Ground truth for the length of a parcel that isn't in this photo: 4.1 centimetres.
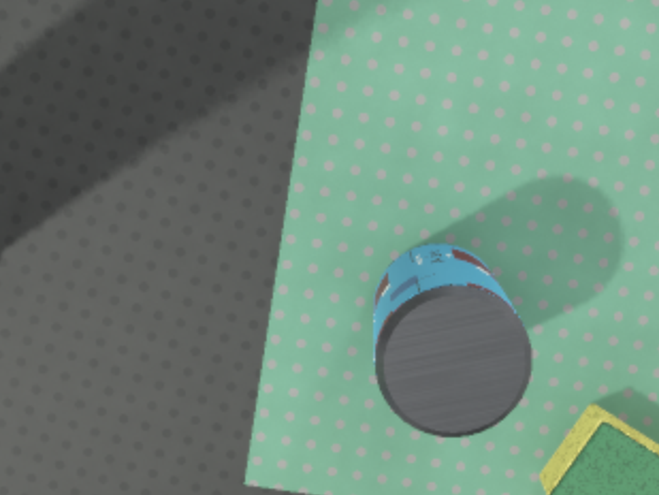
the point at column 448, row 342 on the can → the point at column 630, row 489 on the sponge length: 17.2 centimetres
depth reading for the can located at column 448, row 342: 43.1 centimetres
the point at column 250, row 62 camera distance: 51.9 centimetres
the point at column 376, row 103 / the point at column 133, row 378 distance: 21.3 centimetres
